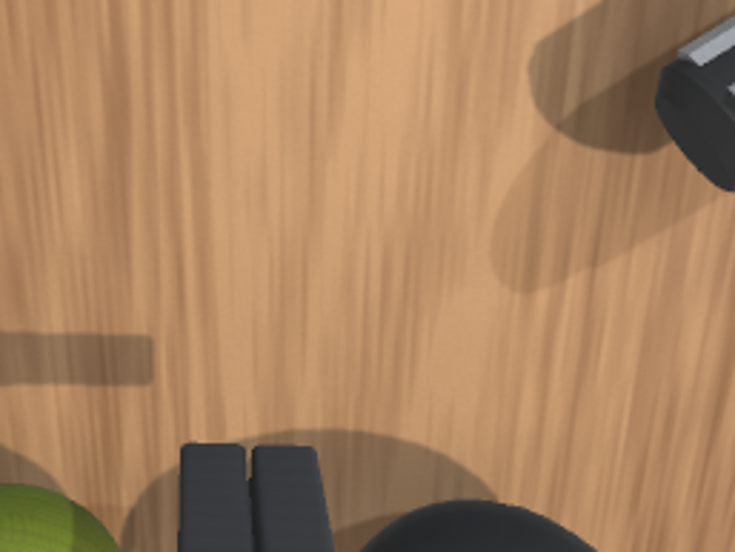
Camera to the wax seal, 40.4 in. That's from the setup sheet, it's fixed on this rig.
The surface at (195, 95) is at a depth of 4.8 in.
